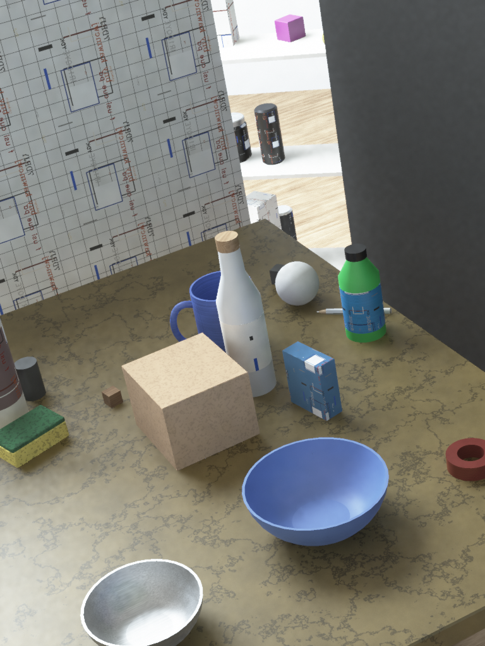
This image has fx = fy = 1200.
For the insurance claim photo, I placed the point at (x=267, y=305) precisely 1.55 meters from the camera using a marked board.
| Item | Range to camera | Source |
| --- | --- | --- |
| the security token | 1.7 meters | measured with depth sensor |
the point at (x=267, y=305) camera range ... 1.55 meters
